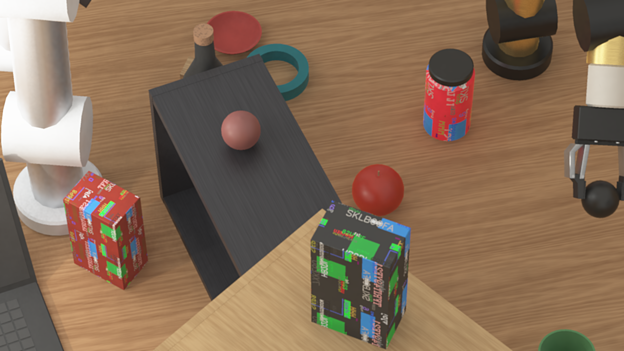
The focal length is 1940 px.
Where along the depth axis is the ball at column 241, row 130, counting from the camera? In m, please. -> 2.76 m
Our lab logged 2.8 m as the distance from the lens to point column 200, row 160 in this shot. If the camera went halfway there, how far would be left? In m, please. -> 1.4 m
